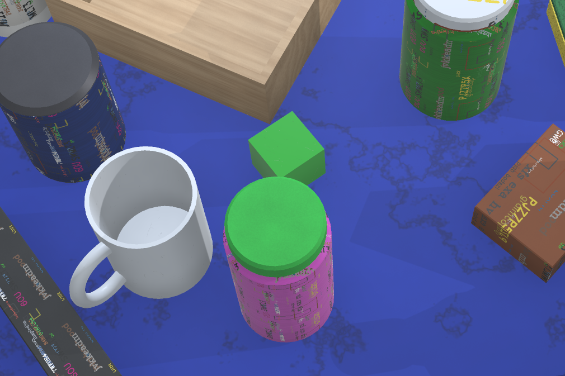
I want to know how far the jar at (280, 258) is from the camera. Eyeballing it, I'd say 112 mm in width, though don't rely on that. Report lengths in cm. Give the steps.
Actual size ~ 6.3 cm
Edges: (228, 261), (332, 257)
Size in the image = sqrt((332 - 228)**2 + (261 - 257)**2) = 104 px
Focal length ~ 1120 px
Depth = focal length * actual size / size in the image = 1120 * 6.3 / 104 = 67.8 cm
